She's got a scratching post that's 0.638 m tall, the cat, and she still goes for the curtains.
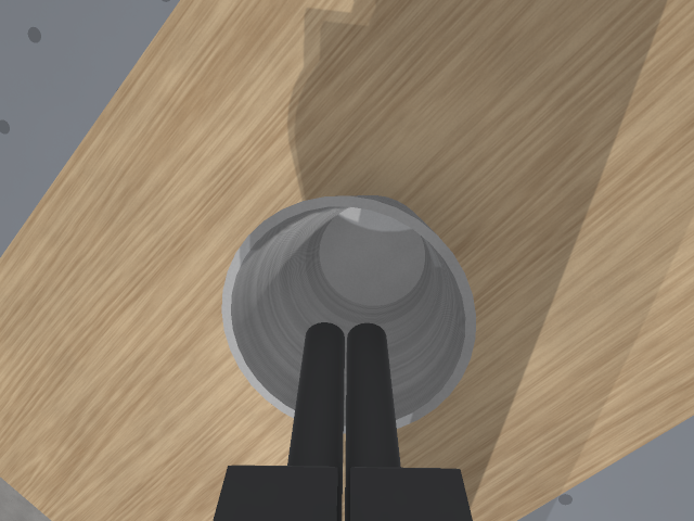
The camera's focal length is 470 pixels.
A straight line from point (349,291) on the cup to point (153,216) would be 0.103 m long.
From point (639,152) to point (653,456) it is 0.144 m.
